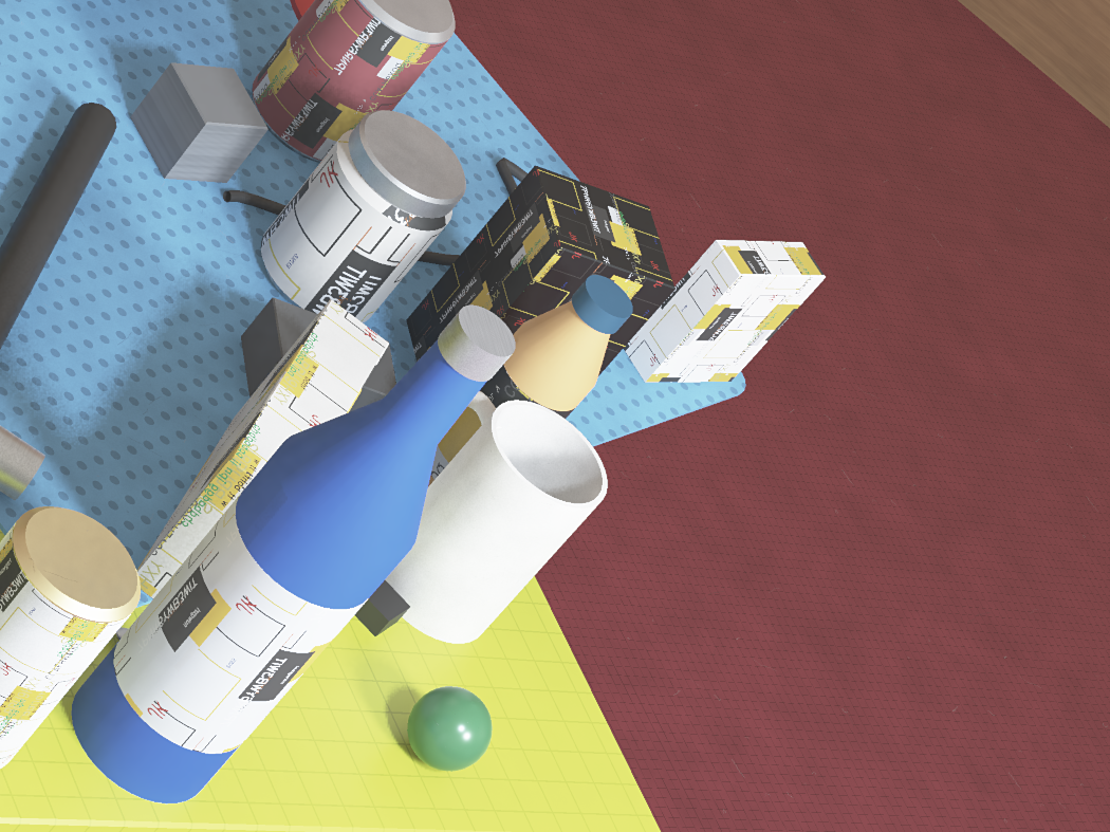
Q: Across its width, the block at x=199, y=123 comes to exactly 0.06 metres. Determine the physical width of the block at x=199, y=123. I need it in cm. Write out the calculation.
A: Real size ≈ 6.0 cm (given)
There's nothing to calculate: the width is 6.0 cm.
